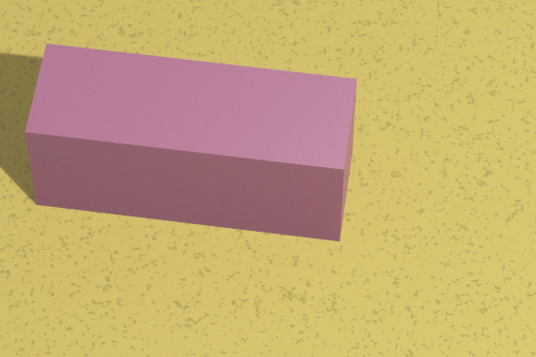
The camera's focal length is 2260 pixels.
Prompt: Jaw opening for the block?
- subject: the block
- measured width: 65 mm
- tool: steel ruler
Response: 65 mm

